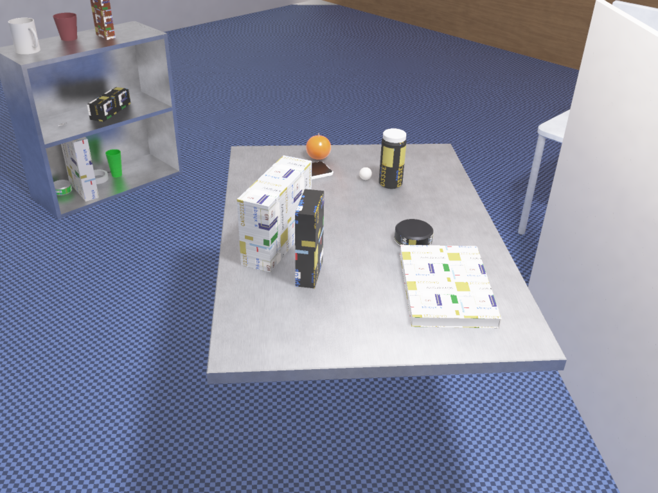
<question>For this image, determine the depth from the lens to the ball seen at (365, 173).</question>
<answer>Approx. 5.6 feet.</answer>
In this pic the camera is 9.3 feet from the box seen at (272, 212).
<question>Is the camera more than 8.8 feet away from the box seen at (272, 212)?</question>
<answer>Yes.</answer>
